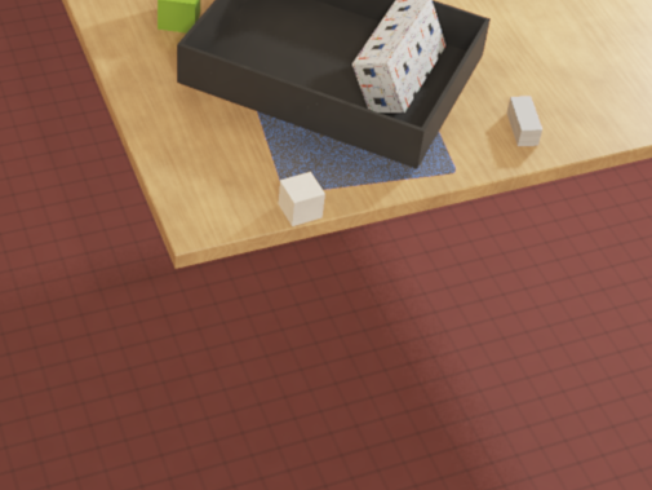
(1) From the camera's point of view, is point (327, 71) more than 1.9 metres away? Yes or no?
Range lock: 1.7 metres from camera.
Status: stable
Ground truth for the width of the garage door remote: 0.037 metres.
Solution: No
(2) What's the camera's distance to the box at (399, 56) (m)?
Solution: 1.62 metres
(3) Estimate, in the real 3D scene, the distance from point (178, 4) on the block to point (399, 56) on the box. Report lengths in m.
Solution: 0.29 metres
